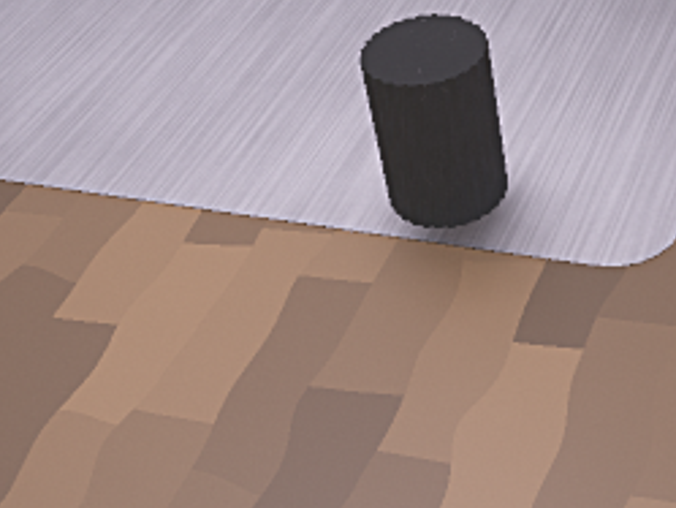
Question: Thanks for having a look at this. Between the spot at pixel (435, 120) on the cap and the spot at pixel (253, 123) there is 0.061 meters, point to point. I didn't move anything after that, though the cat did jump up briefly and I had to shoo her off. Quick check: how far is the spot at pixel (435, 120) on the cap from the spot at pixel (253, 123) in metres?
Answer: 0.061 meters

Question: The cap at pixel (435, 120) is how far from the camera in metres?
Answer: ~0.233 meters

